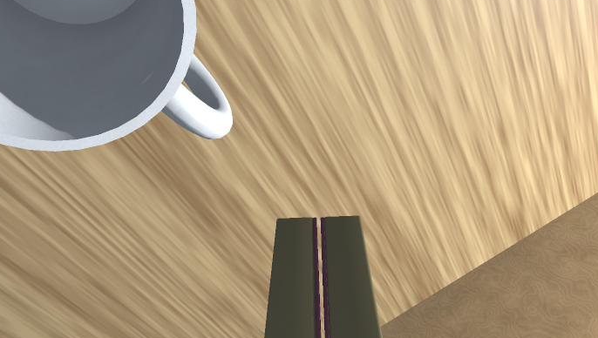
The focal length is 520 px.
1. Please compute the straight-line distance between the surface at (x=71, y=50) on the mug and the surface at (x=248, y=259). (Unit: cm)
16.7 centimeters.
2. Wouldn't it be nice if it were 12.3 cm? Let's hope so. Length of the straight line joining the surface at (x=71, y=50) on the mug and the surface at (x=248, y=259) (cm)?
16.7 centimeters.
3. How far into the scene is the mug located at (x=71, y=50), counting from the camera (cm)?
18.5 centimeters.
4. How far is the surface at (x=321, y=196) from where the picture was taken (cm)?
30.3 centimeters.
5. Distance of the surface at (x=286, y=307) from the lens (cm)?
8.8 centimeters.
